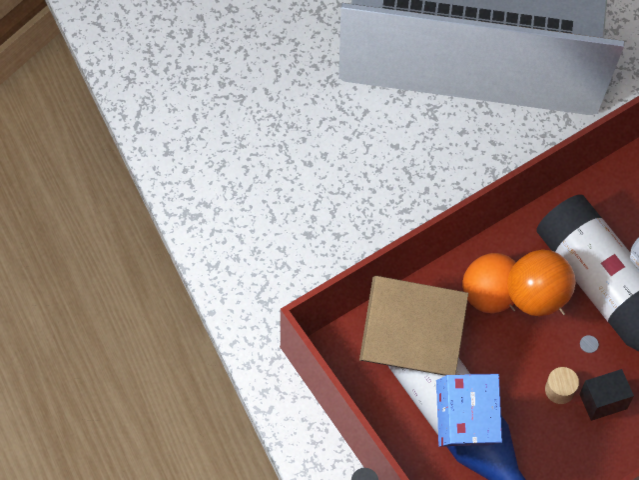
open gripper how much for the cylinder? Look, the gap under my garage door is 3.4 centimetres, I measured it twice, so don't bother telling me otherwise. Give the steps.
Distance from the camera ≈ 214.7 cm
Edge pixels: (548, 380), (575, 391)
Size in pixels = √((575 − 548)² + (391 − 380)²) = 29 px
Focal length ≈ 1750 px
Actual size = distance from the camera × size in pixels ÷ focal length = 214.7 × 29 ÷ 1750 = 3.6 cm
